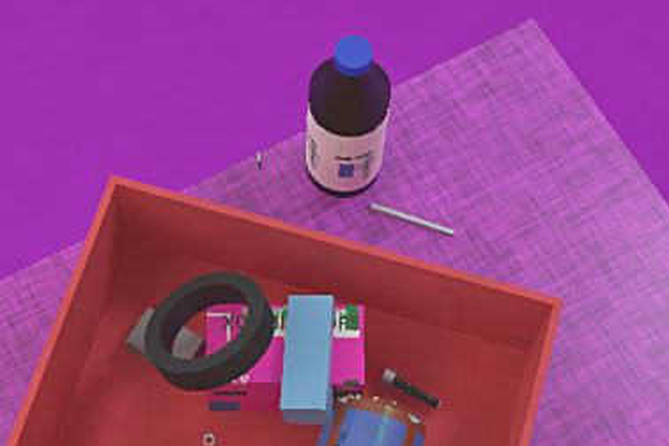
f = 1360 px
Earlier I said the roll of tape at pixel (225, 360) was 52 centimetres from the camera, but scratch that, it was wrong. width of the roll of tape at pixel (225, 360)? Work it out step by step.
Distance from the camera: about 105.7 cm
Edge pixels: (156, 367), (263, 295)
Size in pixels = sqrt((263 - 156)^2 + (367 - 295)^2) = 129 px
Real size = distance from the camera * size in pixels / focal length = 105.7 * 129 / 1360 = 10.0 cm
